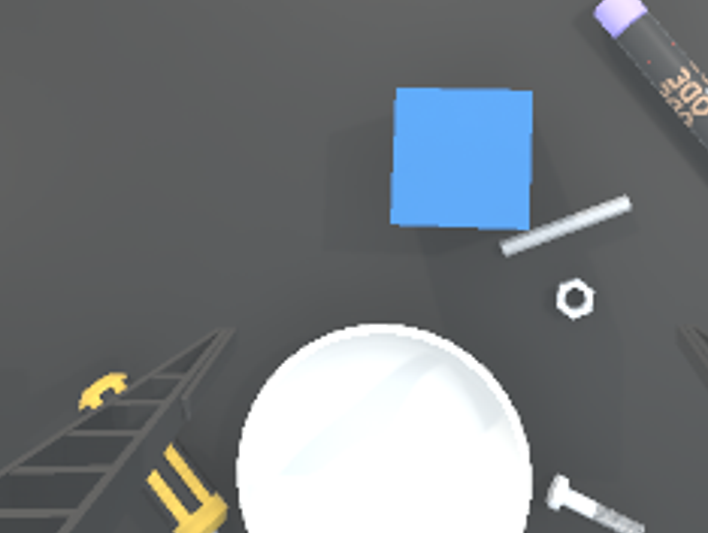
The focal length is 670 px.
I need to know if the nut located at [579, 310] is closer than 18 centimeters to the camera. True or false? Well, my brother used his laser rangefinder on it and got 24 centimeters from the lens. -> false
